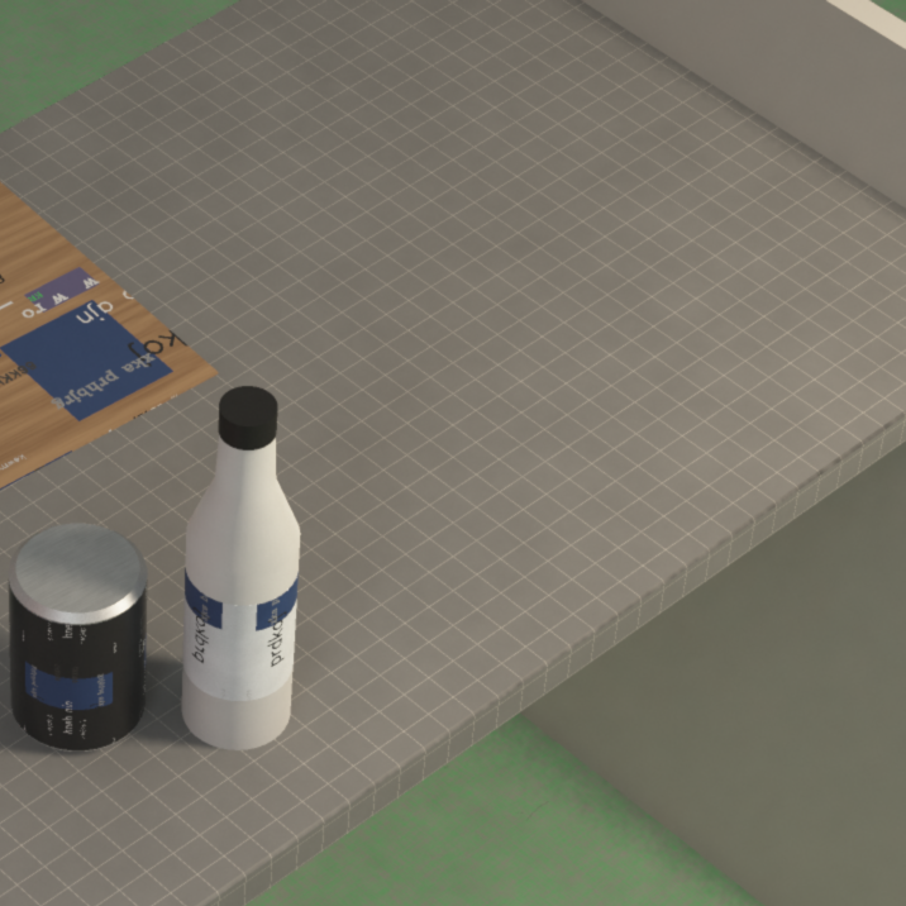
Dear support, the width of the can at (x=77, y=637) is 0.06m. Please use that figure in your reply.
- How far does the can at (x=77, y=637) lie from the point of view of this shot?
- ~1.68m
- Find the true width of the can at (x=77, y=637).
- 0.06m
